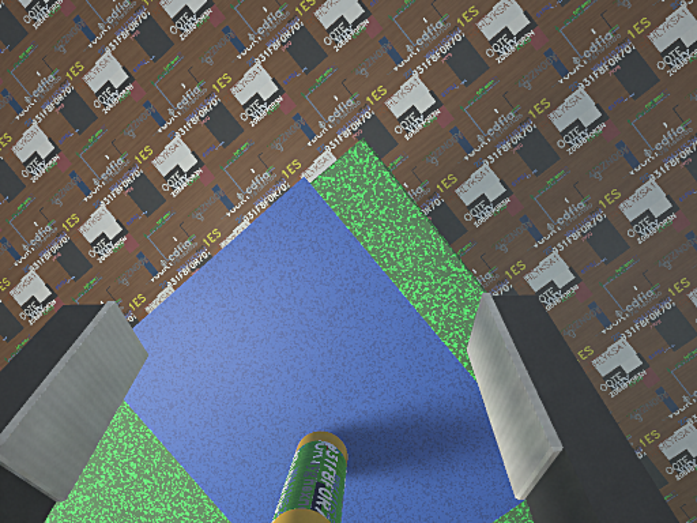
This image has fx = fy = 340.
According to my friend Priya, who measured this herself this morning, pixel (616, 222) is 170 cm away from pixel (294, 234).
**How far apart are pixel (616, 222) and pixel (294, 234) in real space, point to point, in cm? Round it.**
It comes to 170 cm.

